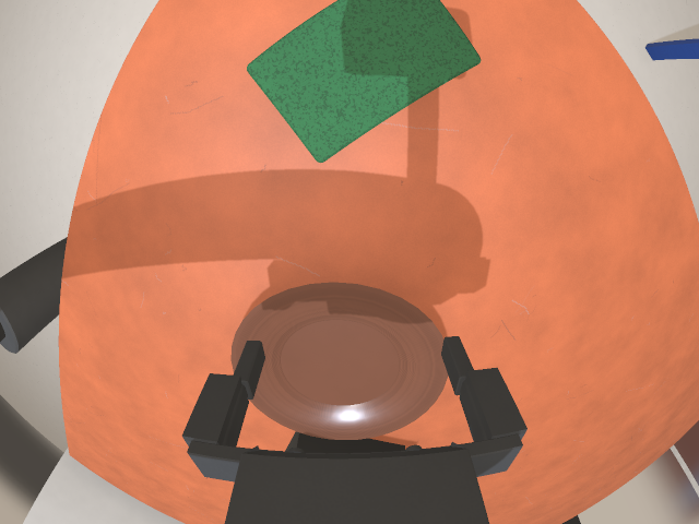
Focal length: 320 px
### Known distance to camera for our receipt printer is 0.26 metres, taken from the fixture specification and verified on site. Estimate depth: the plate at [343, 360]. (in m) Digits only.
0.208

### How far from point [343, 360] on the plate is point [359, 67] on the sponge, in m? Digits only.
0.174

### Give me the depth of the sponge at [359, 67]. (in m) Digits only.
0.117

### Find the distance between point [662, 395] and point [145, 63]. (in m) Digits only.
0.616

